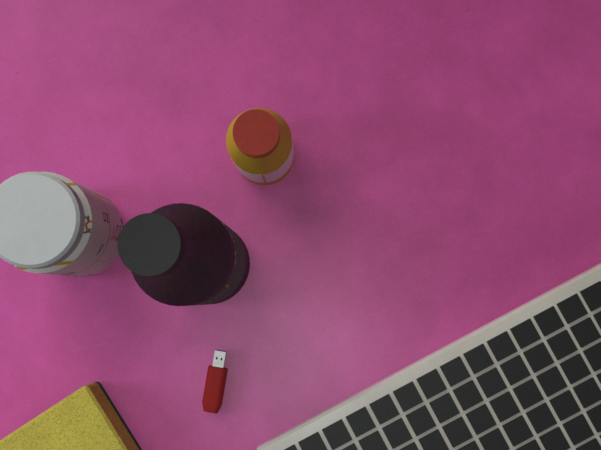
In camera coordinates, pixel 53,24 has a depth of 26 in.
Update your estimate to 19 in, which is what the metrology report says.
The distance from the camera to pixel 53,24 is 19 in.
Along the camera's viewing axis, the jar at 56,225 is 15 in out.
